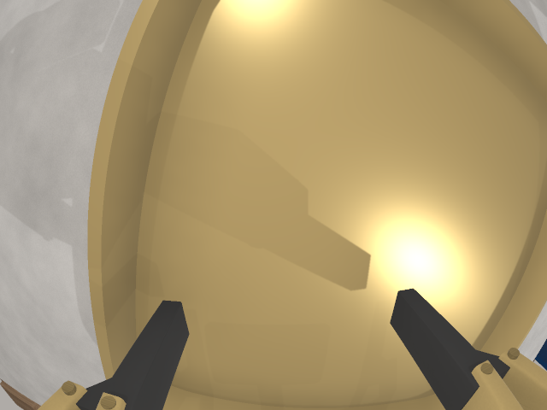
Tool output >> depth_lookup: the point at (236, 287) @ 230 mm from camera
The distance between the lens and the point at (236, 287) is 230 mm.
